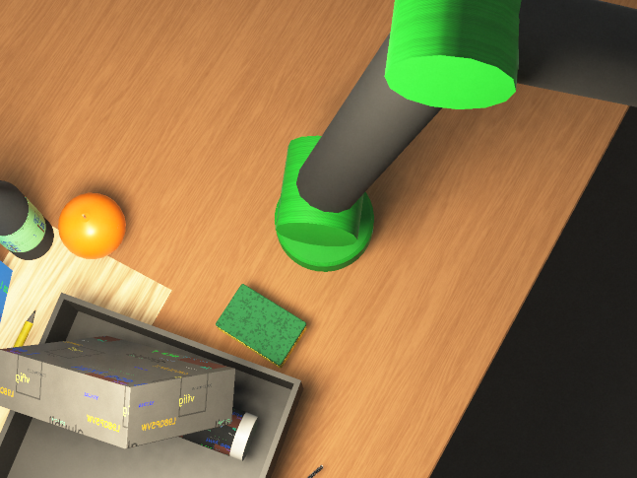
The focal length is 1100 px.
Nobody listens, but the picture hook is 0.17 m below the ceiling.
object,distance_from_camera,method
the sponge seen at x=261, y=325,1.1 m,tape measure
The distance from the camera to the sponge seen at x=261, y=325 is 1.1 m.
